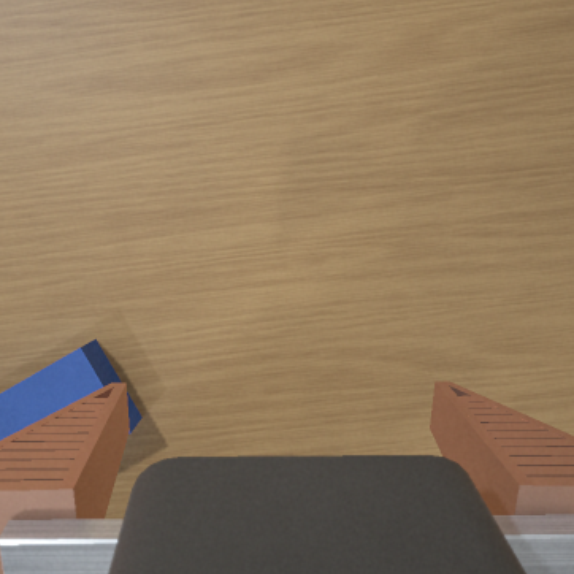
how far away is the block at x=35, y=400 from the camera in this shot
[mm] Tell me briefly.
Depth: 215 millimeters.
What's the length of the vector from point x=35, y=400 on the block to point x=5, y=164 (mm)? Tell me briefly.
Around 97 millimeters, point to point.
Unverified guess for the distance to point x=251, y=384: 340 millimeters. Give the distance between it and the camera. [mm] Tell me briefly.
Roughly 236 millimeters from the viewpoint.
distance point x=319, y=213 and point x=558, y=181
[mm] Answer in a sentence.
My estimate is 96 millimeters.
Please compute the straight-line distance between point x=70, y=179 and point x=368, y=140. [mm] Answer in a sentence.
They're about 122 millimeters apart.
